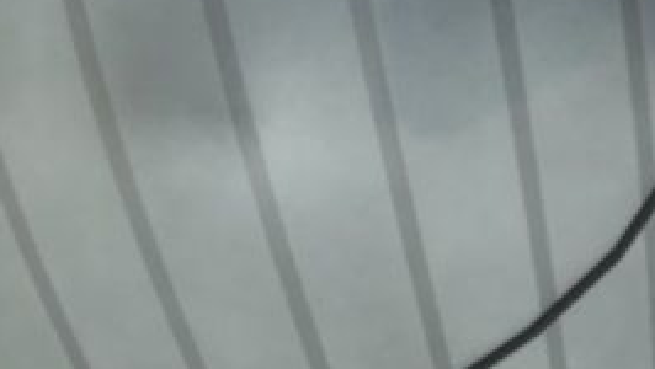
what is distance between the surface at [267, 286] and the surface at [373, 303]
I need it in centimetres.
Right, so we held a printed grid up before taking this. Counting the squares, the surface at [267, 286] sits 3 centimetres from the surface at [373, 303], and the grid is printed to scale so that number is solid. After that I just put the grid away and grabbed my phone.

3cm

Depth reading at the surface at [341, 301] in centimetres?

20.1cm

